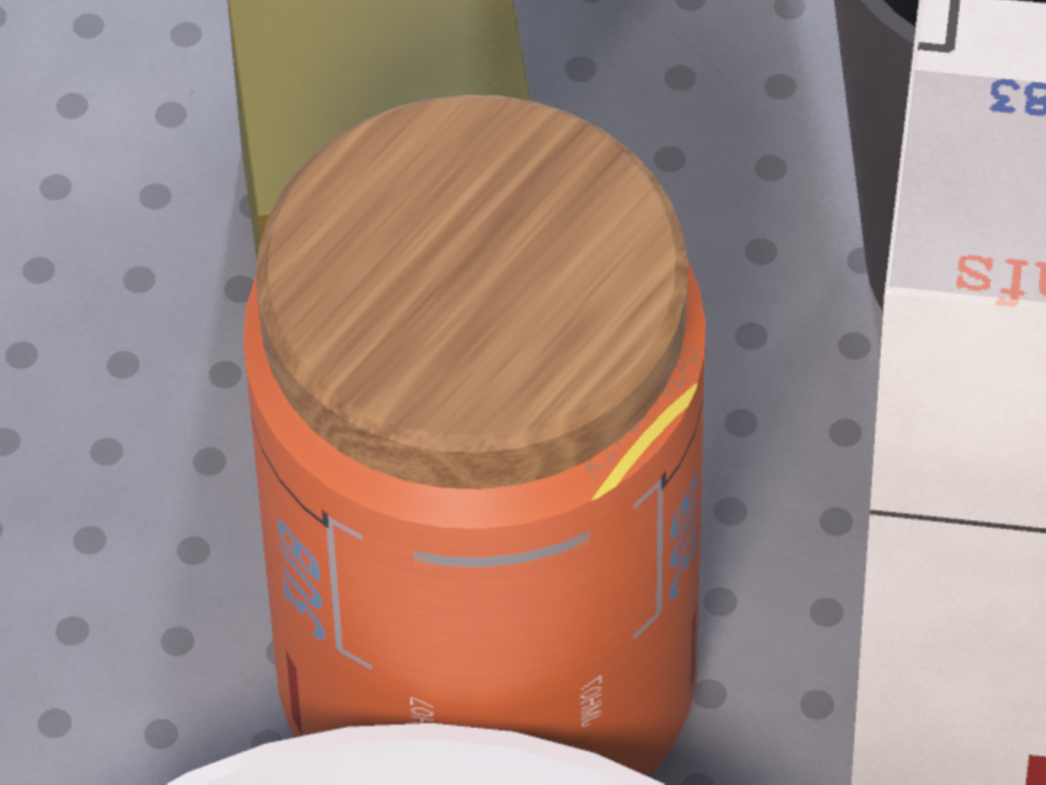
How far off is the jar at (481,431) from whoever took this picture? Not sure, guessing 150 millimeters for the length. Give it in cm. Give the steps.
True size ≈ 10.9 cm
Opposite edges: (466, 726), (480, 96)
Size in pixels = sqrt((480 - 466)^2 + (726 - 96)^2) = 630 px
Focal length ≈ 5670 px
Depth = focal length * true size / size in pixels = 5670 * 10.9 / 630 = 98.1 cm
